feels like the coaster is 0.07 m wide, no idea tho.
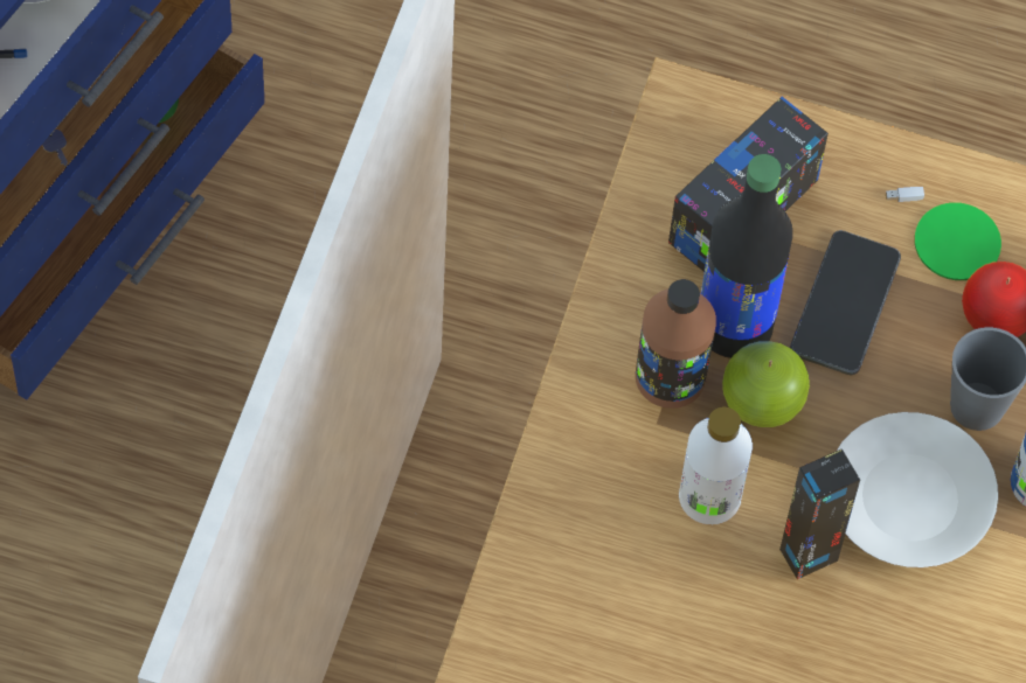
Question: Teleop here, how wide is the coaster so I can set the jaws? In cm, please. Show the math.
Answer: Distance ≈ 363.5 cm
Edges: (922, 261), (990, 217)
Span in pixels = √((990 − 922)² + (261 − 217)²) = 81 px
Focal length ≈ 3650 px
Physical span = distance × span in pixels ÷ focal length = 363.5 × 81 ÷ 3650 = 8.1 cm
